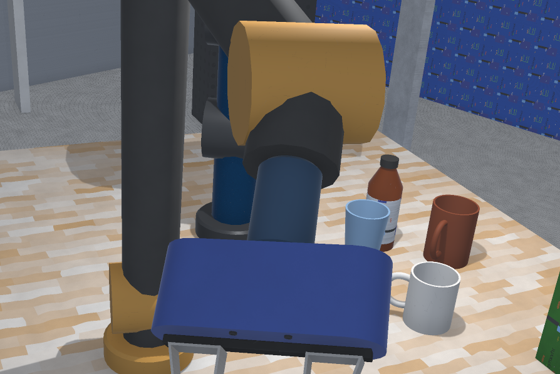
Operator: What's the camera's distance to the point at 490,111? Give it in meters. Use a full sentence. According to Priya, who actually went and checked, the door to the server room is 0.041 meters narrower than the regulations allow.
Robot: Relative to the camera, the point at 490,111 sits at a depth of 4.74 meters.
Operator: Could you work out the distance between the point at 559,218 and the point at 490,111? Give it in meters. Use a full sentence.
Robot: A straight line from the point at 559,218 to the point at 490,111 would be 1.367 meters long.
